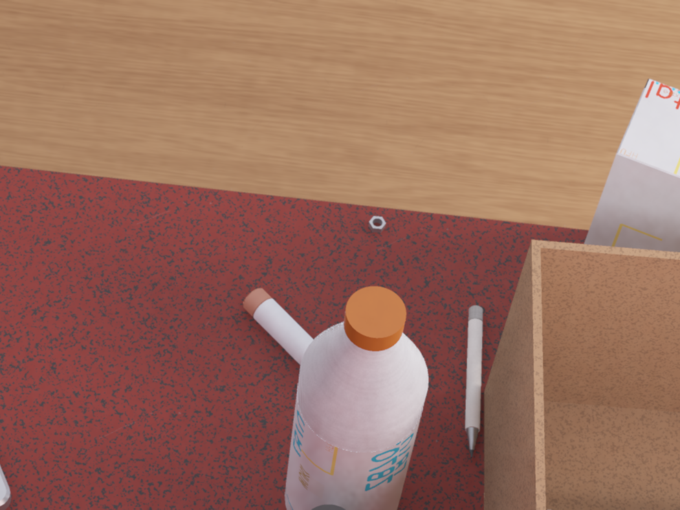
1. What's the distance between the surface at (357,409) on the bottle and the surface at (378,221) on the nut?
~279 mm
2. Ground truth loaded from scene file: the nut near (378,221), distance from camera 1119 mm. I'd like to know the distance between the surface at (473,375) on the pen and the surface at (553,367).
~57 mm
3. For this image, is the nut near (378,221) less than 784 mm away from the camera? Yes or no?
no
